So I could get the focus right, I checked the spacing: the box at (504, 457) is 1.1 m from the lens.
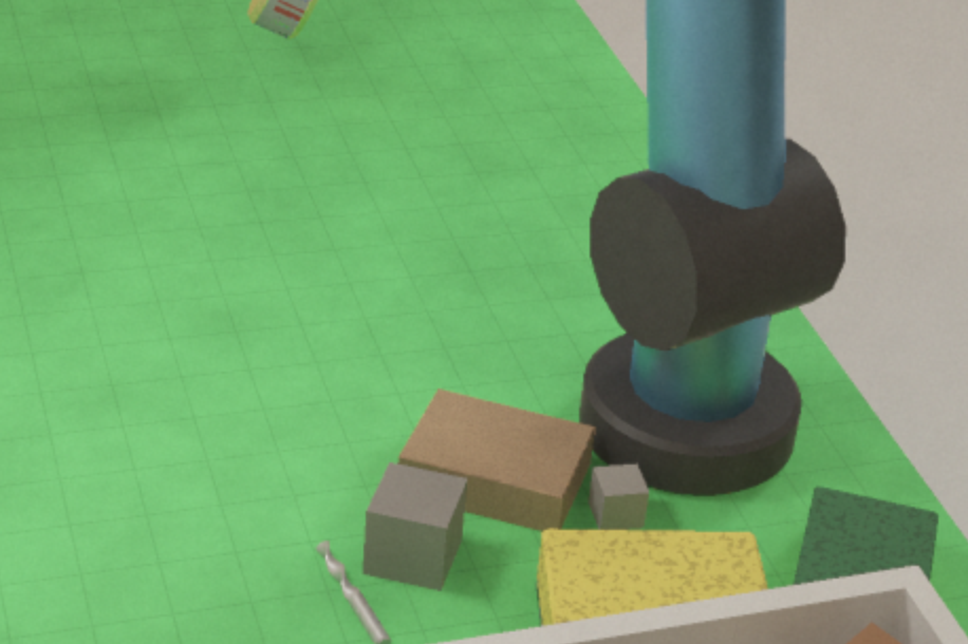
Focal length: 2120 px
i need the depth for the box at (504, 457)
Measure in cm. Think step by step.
Depth = 110.0 cm (as stated)
Answer: 110.0 cm
